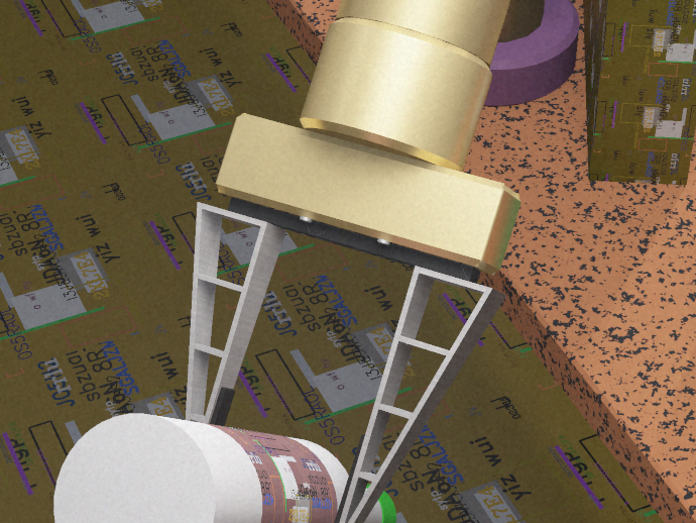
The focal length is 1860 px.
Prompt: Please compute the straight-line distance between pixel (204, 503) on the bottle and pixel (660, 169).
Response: Estimated: 54.9 centimetres.

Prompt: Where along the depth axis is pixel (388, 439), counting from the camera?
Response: It's about 211.8 centimetres away.

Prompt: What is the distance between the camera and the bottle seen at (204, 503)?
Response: That's 61 centimetres.

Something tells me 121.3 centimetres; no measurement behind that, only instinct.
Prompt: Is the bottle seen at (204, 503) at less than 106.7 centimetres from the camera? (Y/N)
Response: Y

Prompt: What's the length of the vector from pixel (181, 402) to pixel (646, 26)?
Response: Around 122.7 centimetres.

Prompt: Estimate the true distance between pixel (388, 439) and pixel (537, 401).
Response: Close to 18.4 centimetres.

